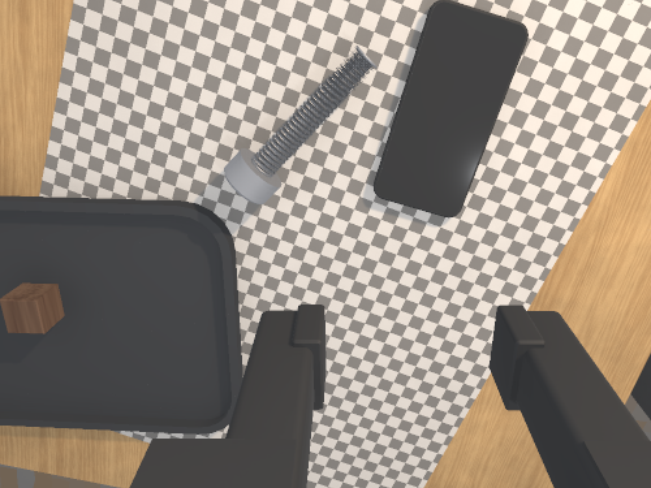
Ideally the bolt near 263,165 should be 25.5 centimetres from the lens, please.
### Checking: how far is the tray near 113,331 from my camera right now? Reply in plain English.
Depth: 43.6 centimetres.

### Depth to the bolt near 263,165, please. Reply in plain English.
I'd estimate 35 centimetres.

